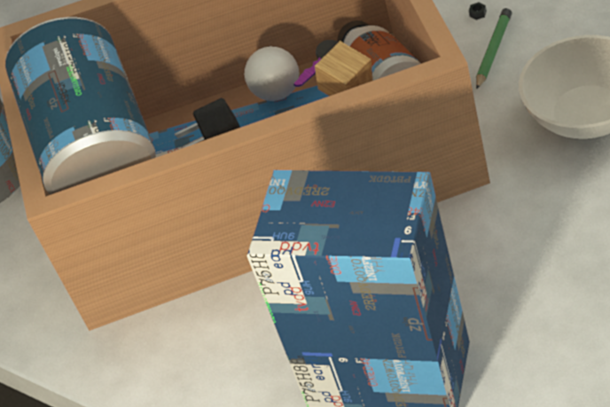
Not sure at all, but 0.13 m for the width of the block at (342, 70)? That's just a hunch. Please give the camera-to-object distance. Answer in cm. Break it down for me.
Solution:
Physical size ≈ 3.6 cm
Edges: (316, 75), (366, 57)
Apparent size = sqrt((366 - 316)^2 + (75 - 57)^2) = 53 px
Focal length ≈ 1470 px
Distance = focal length * physical size / apparent size = 1470 * 3.6 / 53 = 99.8 cm
